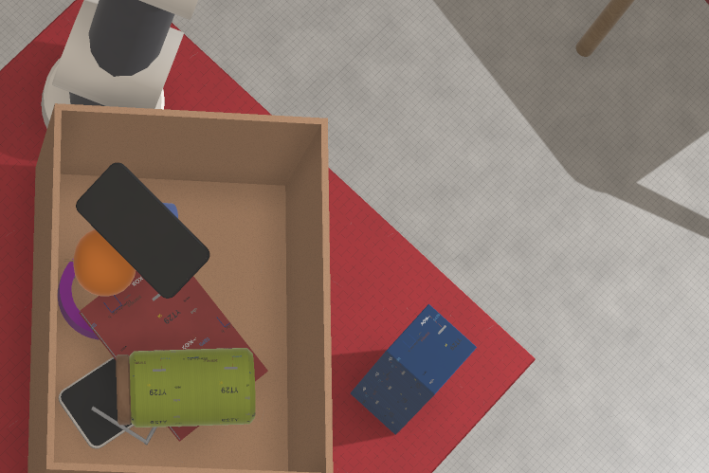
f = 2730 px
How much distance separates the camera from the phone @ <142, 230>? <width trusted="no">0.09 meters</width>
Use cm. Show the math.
Actual span ≈ 7.2 cm
Edge pixels: (119, 253), (166, 206)
Span in the image = √((166 − 119)² + (253 − 206)²) = 66 px
Distance from the camera = focal length × actual span / span in the image = 2730 × 7.2 / 66 = 297.8 cm
